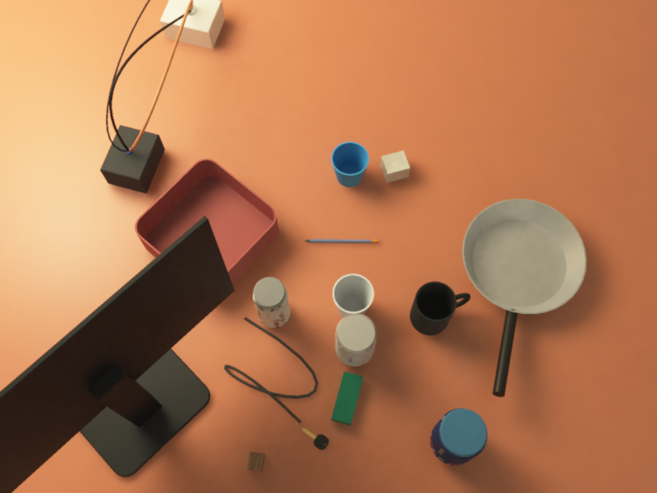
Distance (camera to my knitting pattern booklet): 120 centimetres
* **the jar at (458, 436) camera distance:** 128.2 centimetres
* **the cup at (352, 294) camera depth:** 149.5 centimetres
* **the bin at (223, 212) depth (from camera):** 156.7 centimetres
